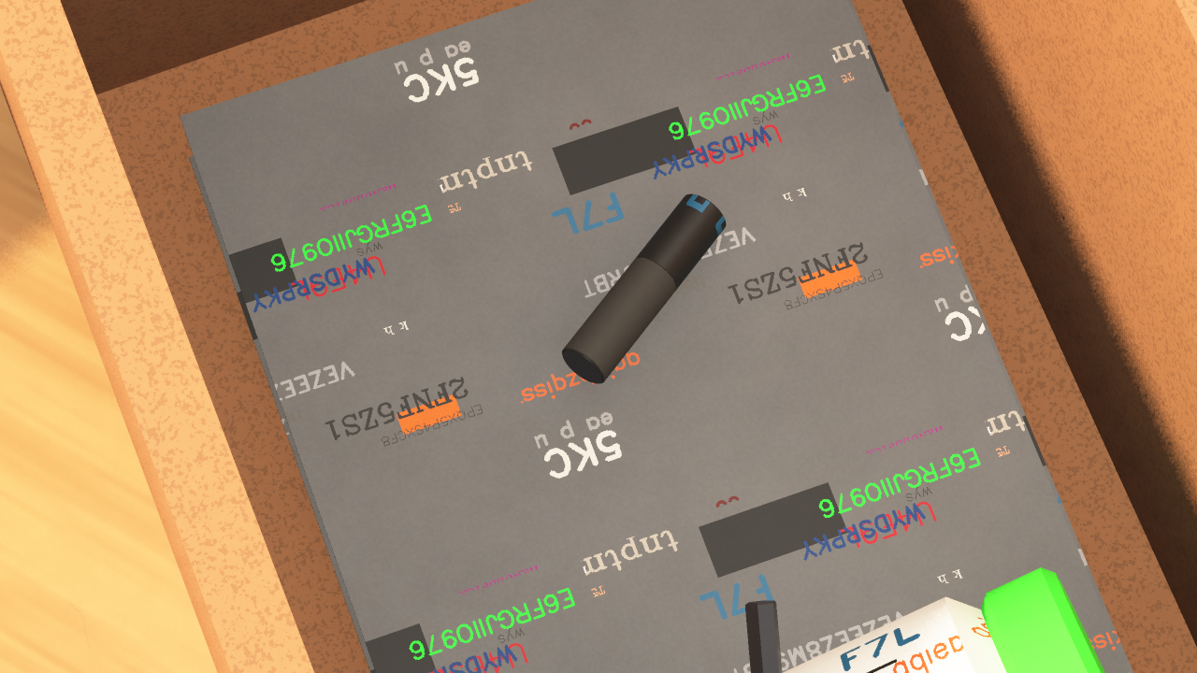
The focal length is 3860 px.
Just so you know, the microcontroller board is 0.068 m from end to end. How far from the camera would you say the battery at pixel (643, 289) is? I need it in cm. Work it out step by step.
True size ≈ 1.0 cm
Opposite edges: (623, 272), (664, 304)
Apparent size = √((664 - 623)² + (304 - 272)²) = 52 px
Distance from the camera = focal length × true size / apparent size = 3860 × 1.0 / 52 = 74.2 cm
